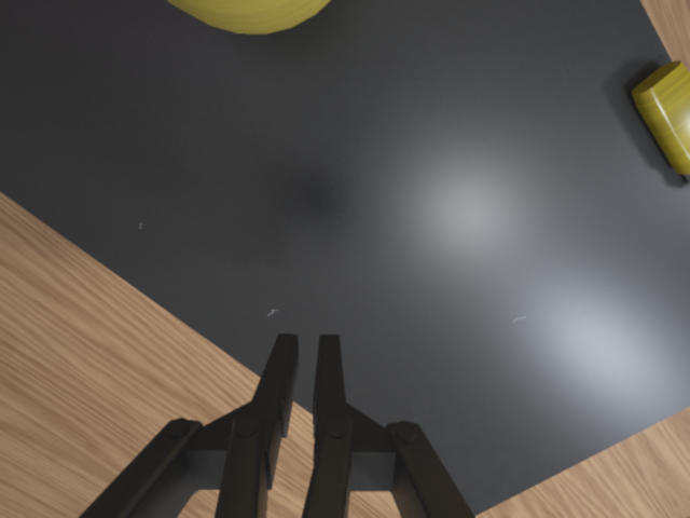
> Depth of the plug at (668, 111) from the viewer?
12.2 centimetres.
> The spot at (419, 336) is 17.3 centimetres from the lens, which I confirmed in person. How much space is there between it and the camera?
17.3 centimetres.
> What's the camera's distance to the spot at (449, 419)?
19.6 centimetres.
